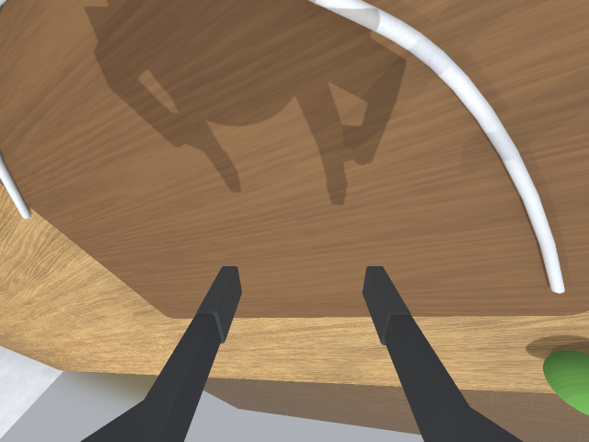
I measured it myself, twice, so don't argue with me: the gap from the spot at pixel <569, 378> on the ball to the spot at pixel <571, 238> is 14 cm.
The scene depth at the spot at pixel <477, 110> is 9.2 cm.
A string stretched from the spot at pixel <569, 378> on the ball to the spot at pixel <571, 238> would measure 14 cm.
